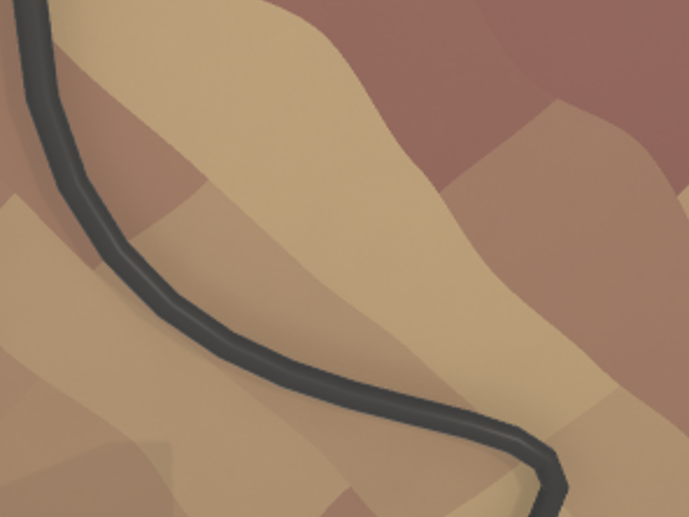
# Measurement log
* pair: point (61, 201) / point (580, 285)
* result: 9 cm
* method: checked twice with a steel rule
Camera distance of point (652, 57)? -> Around 16 cm
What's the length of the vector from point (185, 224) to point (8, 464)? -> Around 6 cm
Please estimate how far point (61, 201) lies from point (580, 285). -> 9 cm
